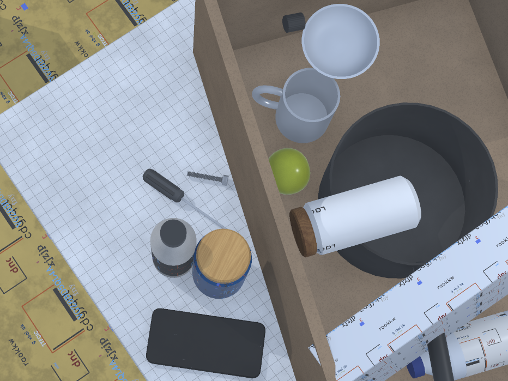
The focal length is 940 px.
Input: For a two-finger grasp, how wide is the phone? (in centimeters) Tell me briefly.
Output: I'd say 6.9 cm.
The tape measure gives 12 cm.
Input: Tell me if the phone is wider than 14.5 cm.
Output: no
